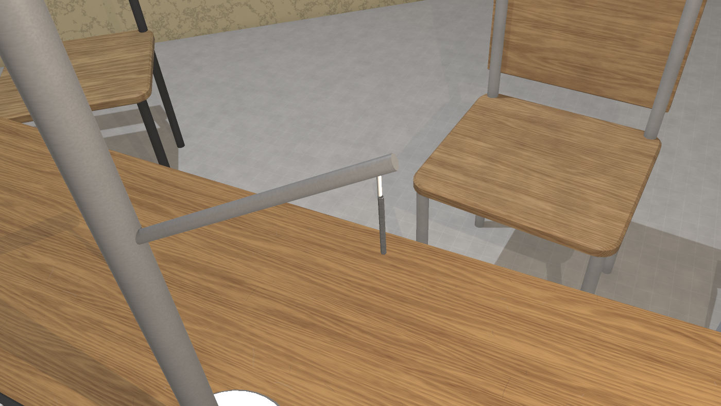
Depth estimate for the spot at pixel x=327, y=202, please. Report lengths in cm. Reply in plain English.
Maybe 194.4 centimeters.

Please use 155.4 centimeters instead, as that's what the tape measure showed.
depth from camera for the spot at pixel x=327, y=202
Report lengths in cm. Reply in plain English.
It's 155.4 centimeters away.

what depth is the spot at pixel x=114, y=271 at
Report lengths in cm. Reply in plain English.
28.1 centimeters.

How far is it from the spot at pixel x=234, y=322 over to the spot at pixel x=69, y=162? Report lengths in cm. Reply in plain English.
It comes to 31.8 centimeters.

